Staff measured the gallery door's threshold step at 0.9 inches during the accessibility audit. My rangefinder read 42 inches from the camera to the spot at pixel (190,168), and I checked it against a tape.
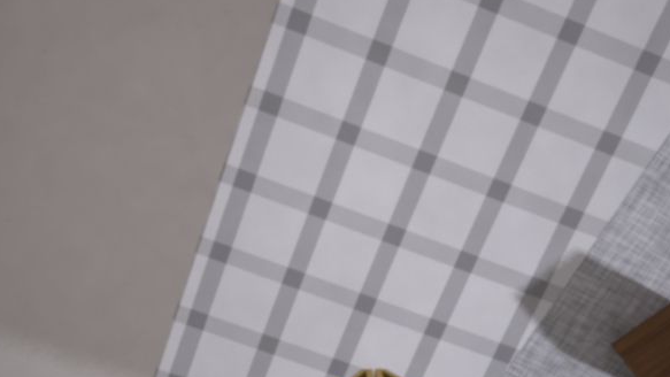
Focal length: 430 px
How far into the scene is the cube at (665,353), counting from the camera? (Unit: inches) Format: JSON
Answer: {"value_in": 8.9}
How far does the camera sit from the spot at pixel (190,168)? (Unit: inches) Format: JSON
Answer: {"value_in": 42}
